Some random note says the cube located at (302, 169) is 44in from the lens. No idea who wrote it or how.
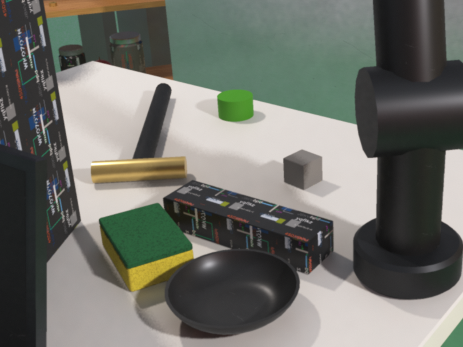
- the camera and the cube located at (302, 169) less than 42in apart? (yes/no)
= Yes.
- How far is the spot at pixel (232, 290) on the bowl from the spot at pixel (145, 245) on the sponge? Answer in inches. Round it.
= 4
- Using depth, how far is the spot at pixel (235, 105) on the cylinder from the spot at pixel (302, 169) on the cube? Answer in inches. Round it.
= 9
